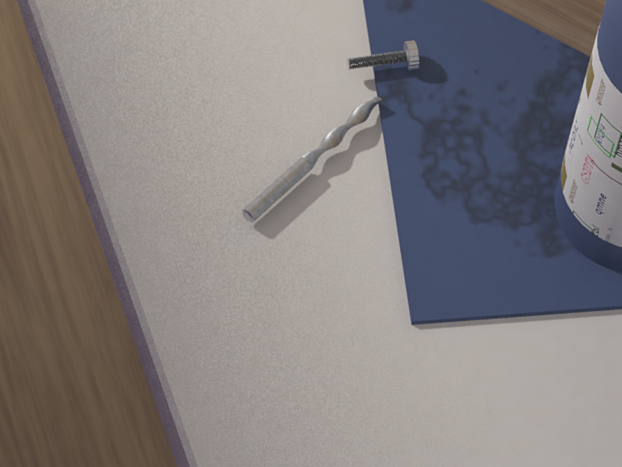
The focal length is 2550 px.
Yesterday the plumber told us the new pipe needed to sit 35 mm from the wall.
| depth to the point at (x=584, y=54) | 839 mm |
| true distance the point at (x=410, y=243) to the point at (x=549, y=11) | 95 mm |
